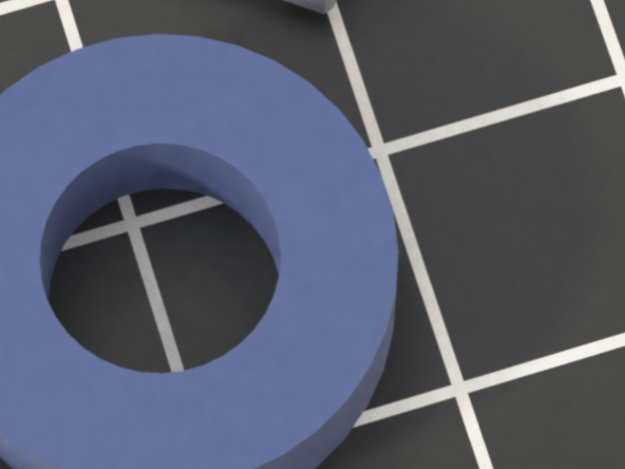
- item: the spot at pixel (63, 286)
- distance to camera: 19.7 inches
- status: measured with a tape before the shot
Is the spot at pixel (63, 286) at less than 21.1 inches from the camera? yes
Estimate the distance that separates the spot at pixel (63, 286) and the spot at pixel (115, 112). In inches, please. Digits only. 1
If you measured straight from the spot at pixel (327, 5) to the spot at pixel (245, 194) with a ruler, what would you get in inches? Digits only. 1.2
